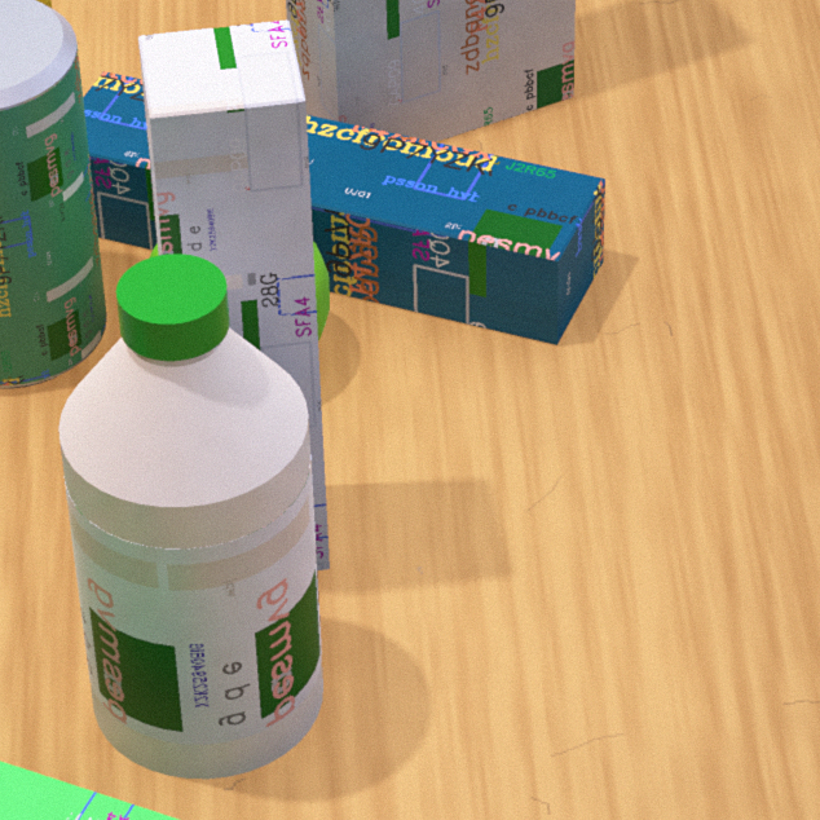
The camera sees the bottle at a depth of 86.6 cm.
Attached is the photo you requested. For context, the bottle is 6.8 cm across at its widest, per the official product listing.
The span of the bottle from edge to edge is 6.8 cm.
